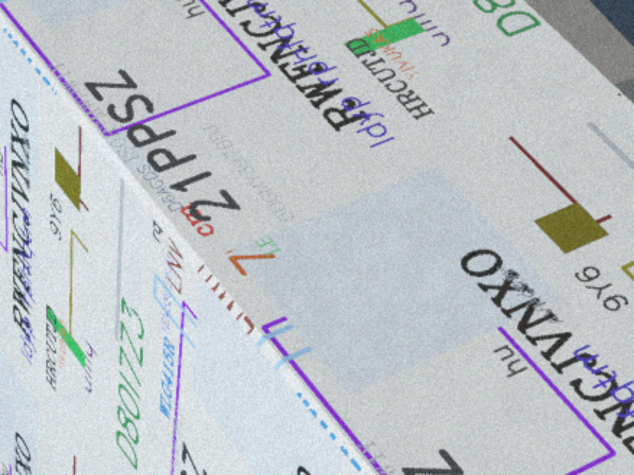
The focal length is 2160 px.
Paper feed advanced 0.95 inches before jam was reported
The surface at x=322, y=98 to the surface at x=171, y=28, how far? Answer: 0.8 inches
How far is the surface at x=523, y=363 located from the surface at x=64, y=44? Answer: 2.6 inches
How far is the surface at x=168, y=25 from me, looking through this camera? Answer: 9.9 inches
